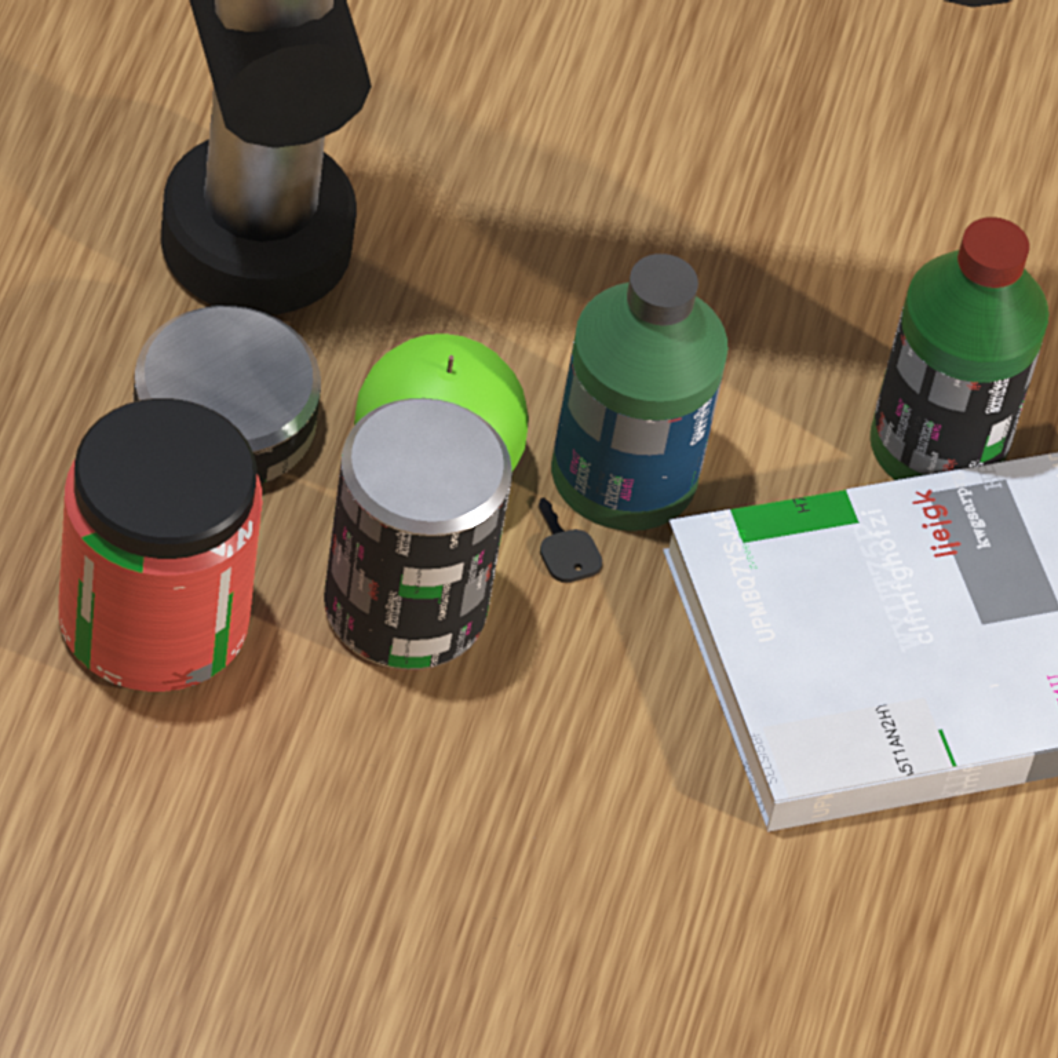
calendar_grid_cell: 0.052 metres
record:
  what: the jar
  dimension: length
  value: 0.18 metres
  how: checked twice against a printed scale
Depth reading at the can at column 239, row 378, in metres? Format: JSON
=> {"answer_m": 3.04}
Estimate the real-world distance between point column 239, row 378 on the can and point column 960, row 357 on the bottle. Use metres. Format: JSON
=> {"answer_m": 0.44}
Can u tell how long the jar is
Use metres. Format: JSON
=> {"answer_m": 0.18}
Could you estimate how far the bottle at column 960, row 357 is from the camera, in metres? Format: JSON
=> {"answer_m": 2.98}
